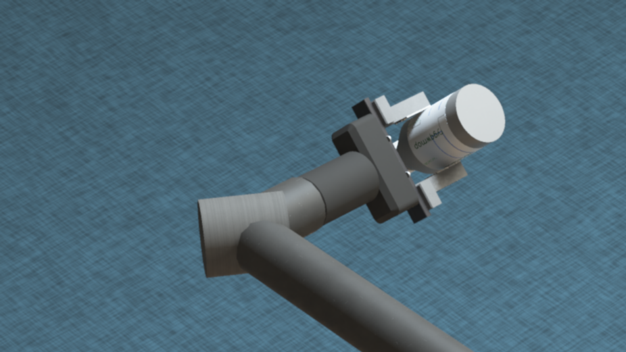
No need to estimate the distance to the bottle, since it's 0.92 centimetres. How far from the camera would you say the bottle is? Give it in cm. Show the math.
0.92 centimetres can't be right, so I'll go by the picture.
Real span ≈ 9.9 cm
Edges: (401, 158), (499, 102)
Span in the image = √((499 - 401)² + (158 - 102)²) = 113 px
Focal length ≈ 2660 px
Distance from the camera = focal length · real span / span in the image = 2660 · 9.9 / 113 = 233.0 cm
